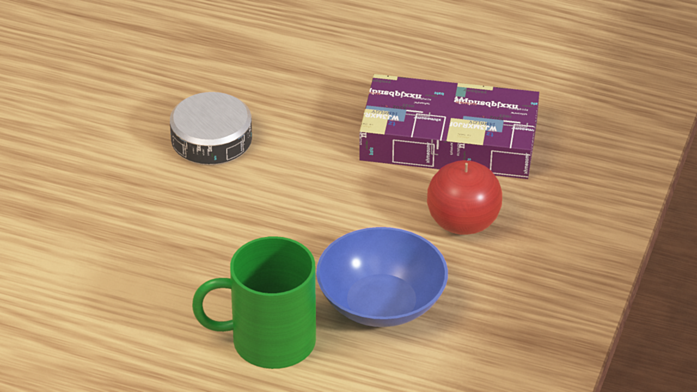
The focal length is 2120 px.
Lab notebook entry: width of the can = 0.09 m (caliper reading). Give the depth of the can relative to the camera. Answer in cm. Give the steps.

True span = 9.0 cm (as stated)
Edges: (170, 128), (251, 128)
Span in the image = 251 - 170 = 81 px
Depth = focal length × true span / span in the image = 2120 × 9.0 / 81 = 235.6 cm
